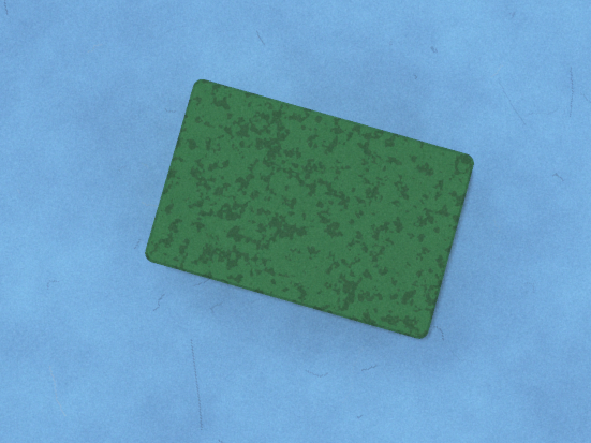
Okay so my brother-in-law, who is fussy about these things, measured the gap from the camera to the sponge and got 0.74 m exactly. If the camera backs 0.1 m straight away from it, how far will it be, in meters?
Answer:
0.84 m.
